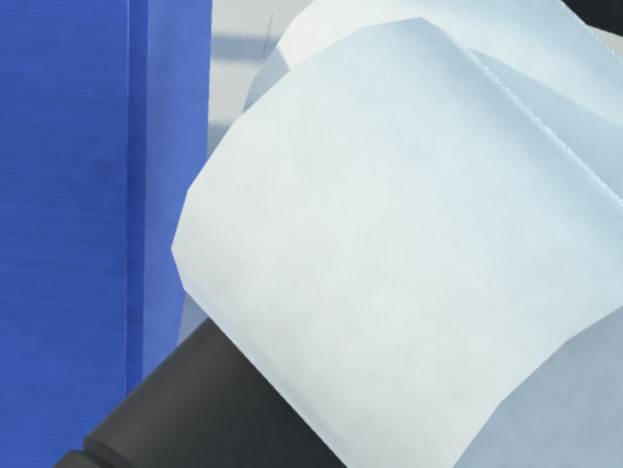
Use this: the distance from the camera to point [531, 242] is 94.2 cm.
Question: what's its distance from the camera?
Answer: 94.2 cm

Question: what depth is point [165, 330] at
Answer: 127.8 cm

